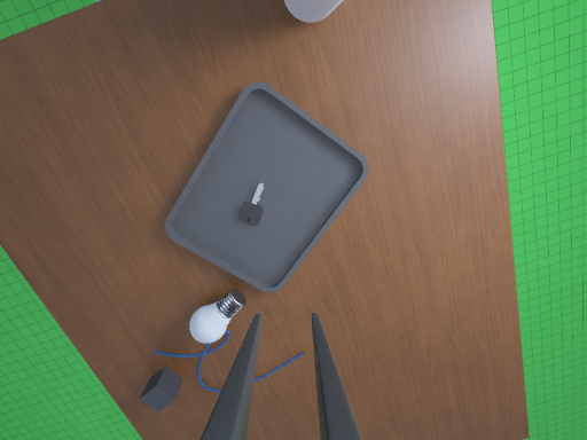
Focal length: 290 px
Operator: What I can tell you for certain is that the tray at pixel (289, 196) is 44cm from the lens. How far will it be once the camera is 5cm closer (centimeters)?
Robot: 39
